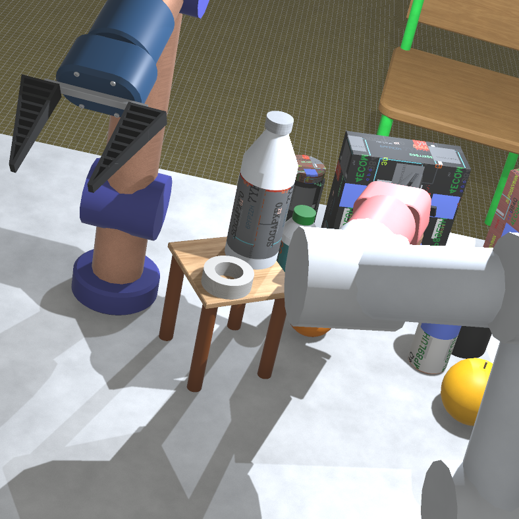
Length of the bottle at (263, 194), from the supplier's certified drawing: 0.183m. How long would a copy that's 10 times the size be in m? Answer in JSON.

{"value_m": 1.83}

